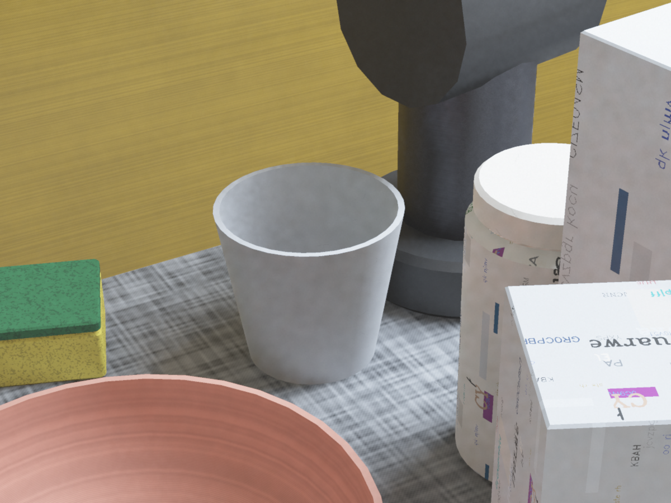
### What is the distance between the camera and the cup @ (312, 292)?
626 mm

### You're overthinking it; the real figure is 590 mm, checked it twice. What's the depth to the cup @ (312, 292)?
590 mm

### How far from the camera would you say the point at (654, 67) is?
402 mm

